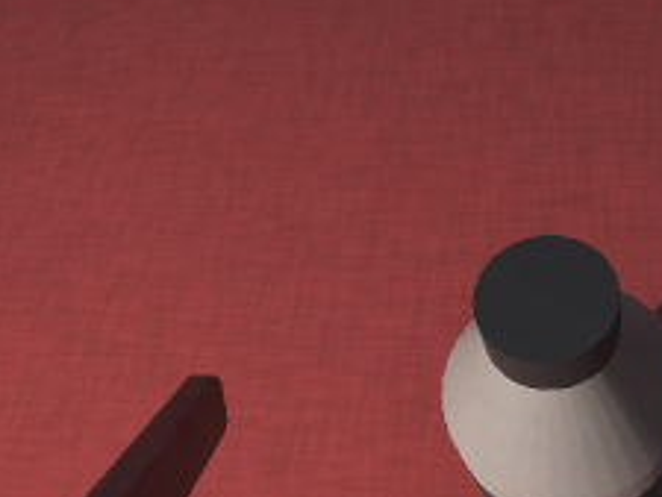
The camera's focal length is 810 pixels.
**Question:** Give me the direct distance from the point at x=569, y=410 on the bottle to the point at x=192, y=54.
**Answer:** I get 350 millimeters.

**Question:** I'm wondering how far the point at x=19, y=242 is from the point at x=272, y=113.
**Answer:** Somewhere around 133 millimeters.

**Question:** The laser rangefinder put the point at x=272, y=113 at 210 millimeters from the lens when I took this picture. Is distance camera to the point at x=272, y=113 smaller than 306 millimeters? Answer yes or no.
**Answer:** yes

